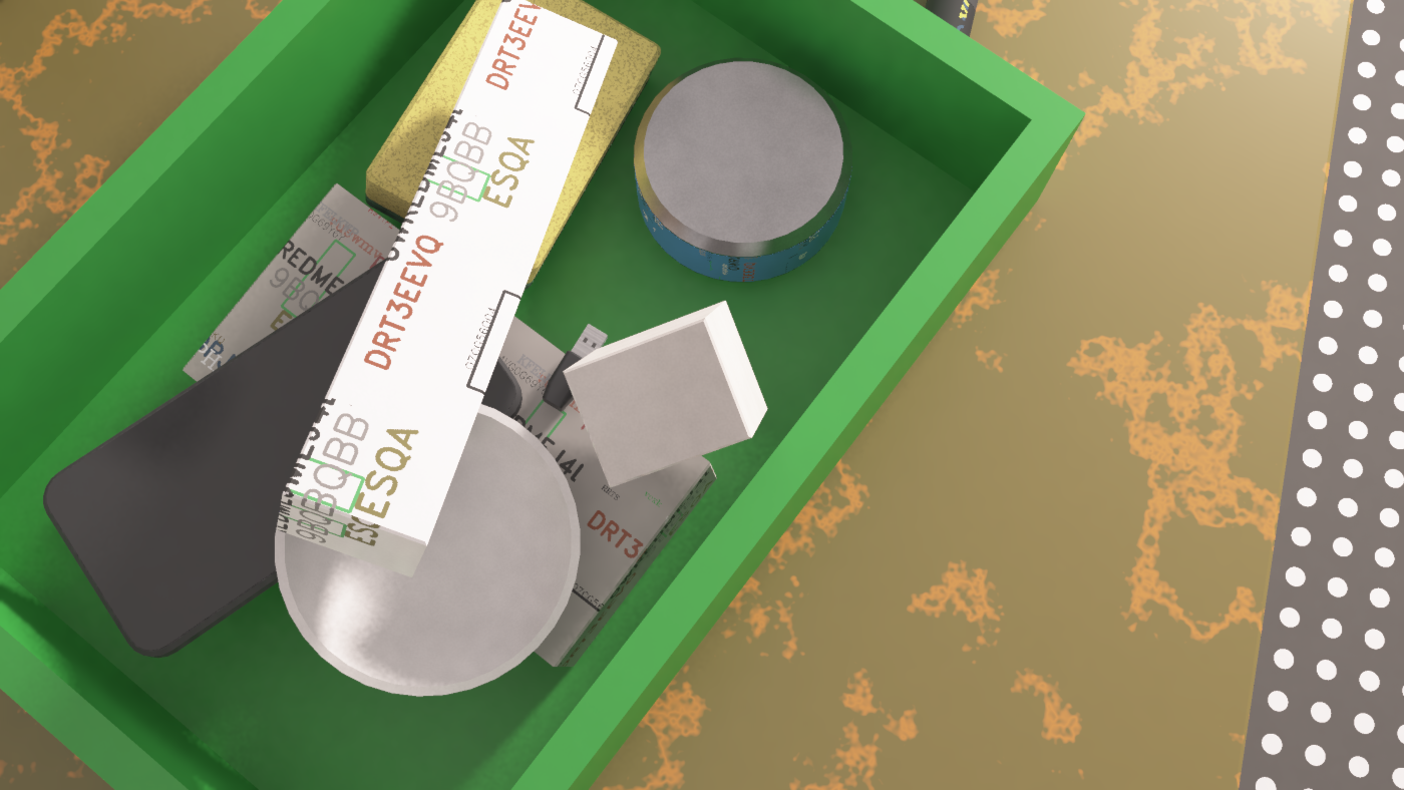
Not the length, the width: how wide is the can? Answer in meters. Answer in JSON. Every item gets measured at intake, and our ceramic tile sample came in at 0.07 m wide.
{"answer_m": 0.08}
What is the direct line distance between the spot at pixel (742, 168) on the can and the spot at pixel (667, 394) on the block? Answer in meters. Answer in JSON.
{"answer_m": 0.13}
